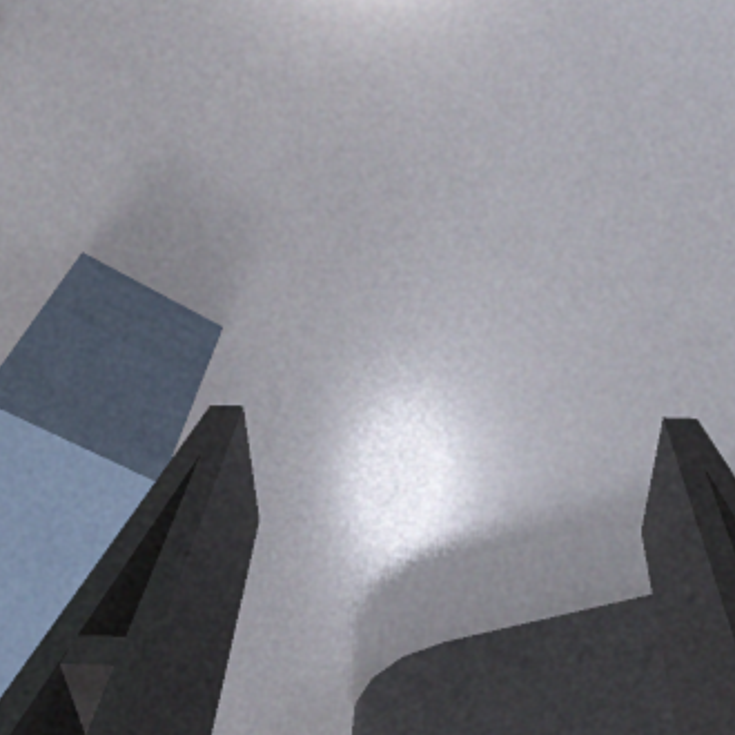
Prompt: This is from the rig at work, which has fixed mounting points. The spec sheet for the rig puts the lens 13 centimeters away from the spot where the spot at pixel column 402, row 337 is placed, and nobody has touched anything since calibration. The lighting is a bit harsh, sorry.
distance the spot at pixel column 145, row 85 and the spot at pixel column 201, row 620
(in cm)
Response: 7.6 centimeters

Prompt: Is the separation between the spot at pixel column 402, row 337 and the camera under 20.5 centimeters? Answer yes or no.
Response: Yes

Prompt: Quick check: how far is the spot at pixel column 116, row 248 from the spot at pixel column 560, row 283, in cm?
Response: 6.1 centimeters

